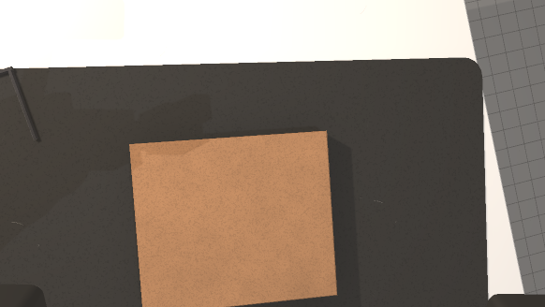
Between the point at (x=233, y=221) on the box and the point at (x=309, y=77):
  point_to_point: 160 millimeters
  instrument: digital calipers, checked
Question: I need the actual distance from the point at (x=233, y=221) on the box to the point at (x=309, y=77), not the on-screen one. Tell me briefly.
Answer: 160 millimeters, going by the figure you gave.

